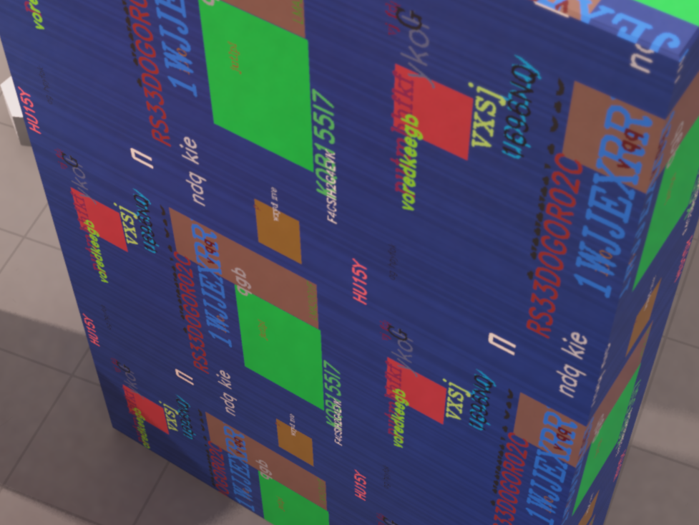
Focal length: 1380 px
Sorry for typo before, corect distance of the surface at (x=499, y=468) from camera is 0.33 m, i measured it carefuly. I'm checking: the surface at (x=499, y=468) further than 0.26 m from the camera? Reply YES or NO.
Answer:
YES.
